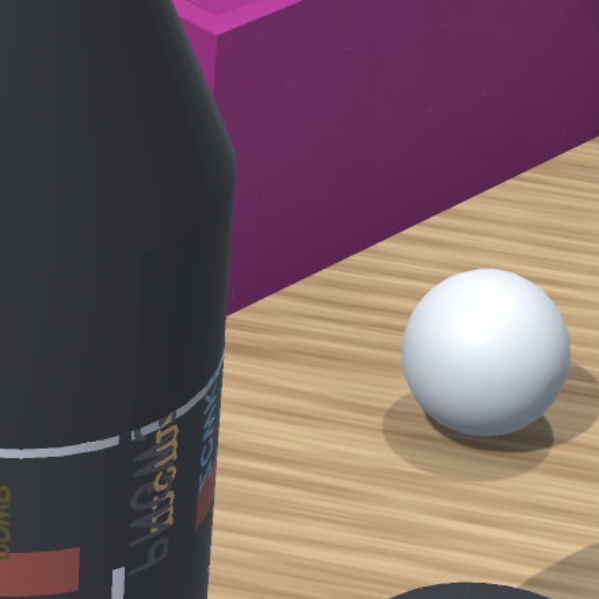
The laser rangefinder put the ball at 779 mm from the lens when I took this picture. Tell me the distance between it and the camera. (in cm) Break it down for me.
Depth ≈ 77.9 cm (as stated)
So the depth is 77.9 cm.
